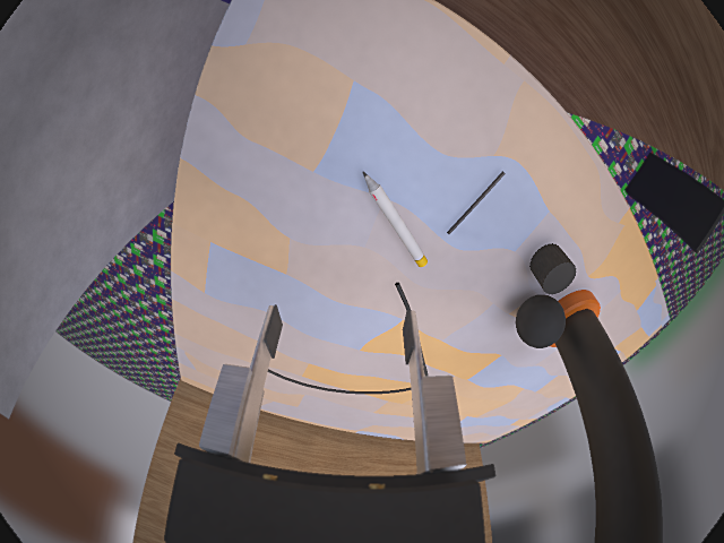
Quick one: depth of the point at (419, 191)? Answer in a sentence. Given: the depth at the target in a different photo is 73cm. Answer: The depth is 18.9cm.
